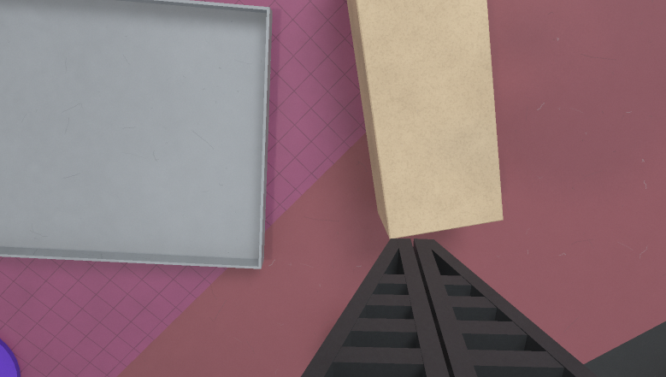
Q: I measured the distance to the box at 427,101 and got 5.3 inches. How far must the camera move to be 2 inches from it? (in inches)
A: It works out to 3.3 inches.
